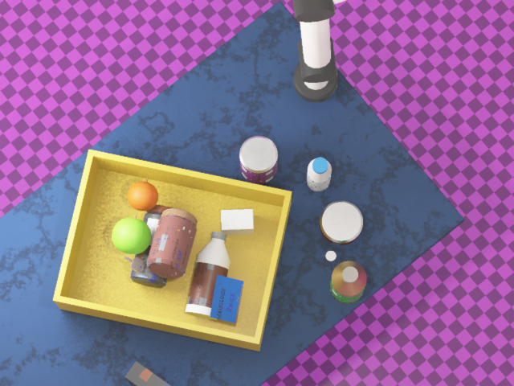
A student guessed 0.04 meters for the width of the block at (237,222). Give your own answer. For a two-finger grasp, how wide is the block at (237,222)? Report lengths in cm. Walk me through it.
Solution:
Depth ≈ 349.1 cm
Opposite edges: (222, 222), (253, 221)
Size in the image = √((253 - 222)² + (222 - 221)²) = 31 px
Focal length ≈ 1800 px
Actual size = depth × size in the image / focal length = 349.1 × 31 / 1800 = 6.0 cm
